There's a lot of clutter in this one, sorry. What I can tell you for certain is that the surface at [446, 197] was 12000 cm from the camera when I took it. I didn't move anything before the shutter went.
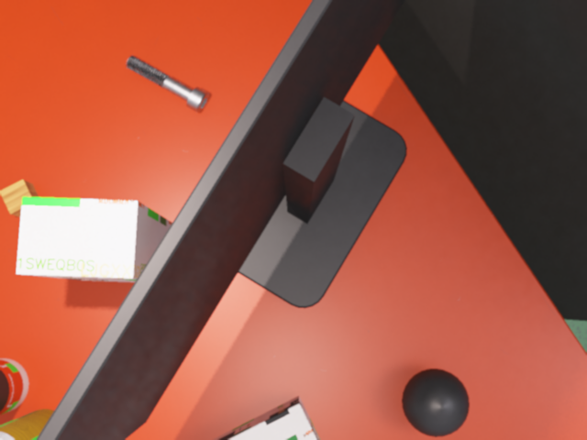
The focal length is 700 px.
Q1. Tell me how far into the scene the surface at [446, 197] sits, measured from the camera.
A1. Roughly 76.4 cm. The 12000 cm figure must have the wrong number or unit.

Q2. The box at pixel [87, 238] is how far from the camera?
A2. 57.4 cm

